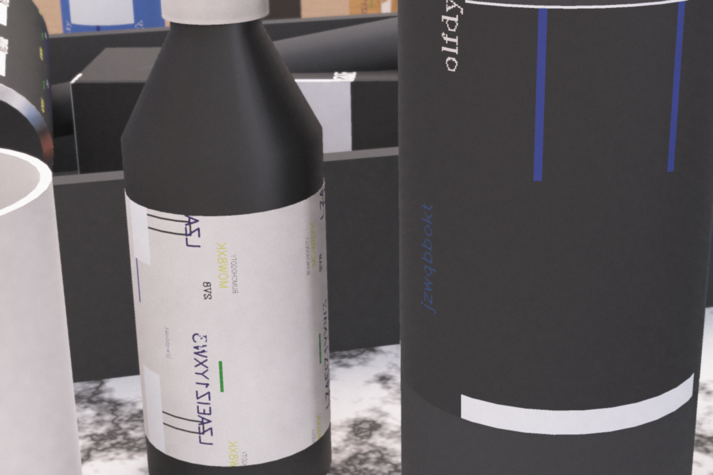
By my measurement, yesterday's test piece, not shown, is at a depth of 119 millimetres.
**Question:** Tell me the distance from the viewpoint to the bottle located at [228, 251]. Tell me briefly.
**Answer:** The bottle located at [228, 251] has a depth from the camera of 370 millimetres.

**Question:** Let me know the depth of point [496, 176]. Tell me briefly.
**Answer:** The distance from the camera to point [496, 176] is 337 millimetres.

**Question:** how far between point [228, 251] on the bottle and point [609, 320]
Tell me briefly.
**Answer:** A string stretched from point [228, 251] on the bottle to point [609, 320] would measure 105 millimetres.

